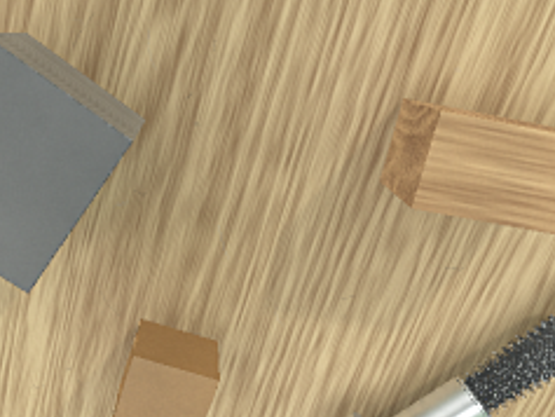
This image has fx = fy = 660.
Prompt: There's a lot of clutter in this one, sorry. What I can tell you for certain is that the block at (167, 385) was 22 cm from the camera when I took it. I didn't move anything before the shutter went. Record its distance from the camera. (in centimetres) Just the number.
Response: 22

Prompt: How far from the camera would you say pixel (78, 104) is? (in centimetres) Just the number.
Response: 17.9

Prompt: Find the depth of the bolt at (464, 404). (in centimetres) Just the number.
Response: 23.9

